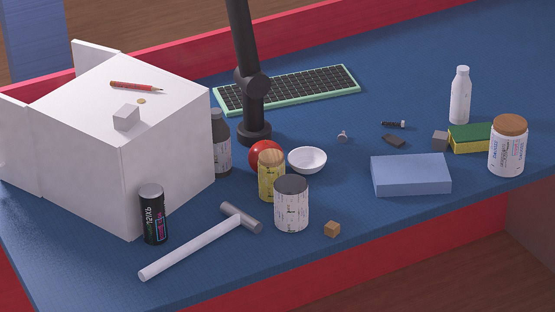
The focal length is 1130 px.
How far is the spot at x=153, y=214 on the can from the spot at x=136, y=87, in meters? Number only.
0.29
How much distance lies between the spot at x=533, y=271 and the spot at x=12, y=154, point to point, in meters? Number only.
1.91
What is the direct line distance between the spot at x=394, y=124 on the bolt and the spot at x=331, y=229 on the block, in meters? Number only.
0.45
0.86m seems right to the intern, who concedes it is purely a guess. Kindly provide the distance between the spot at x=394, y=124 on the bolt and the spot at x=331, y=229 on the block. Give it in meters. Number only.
0.45
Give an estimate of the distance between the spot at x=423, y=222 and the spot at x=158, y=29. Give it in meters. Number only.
1.95
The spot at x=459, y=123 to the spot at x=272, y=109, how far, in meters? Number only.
0.47
